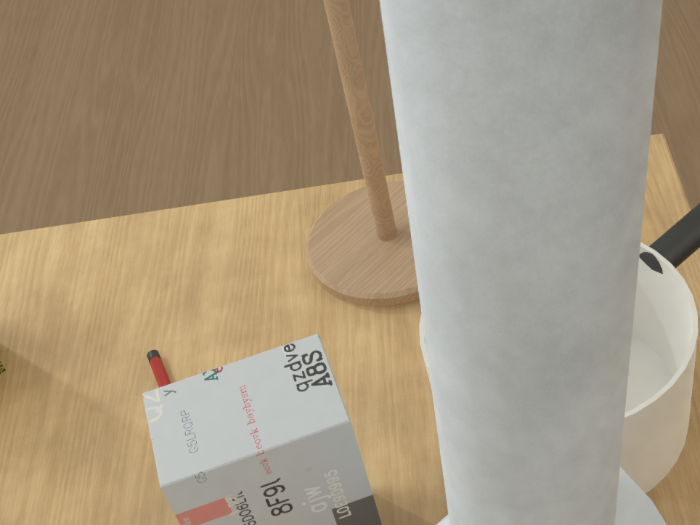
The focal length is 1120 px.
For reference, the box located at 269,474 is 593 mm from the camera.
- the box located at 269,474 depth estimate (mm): 593
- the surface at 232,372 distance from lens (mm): 621
